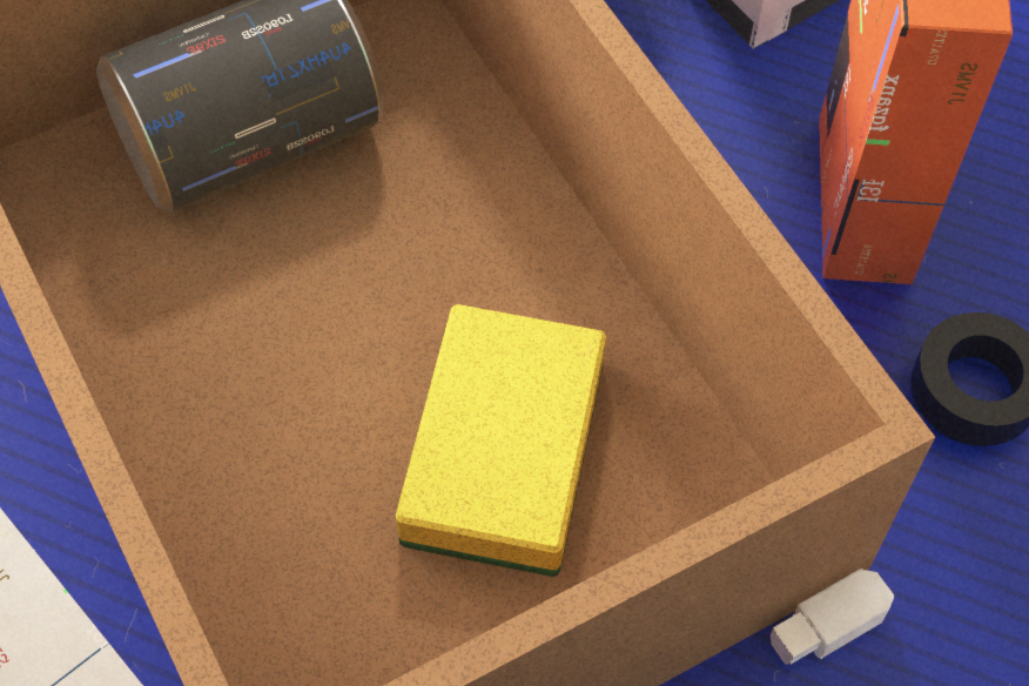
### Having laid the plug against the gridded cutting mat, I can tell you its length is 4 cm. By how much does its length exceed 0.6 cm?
3.4 cm

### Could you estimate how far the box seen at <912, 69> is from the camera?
roughly 48.5 cm

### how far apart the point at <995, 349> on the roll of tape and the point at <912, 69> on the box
roughly 12.2 cm

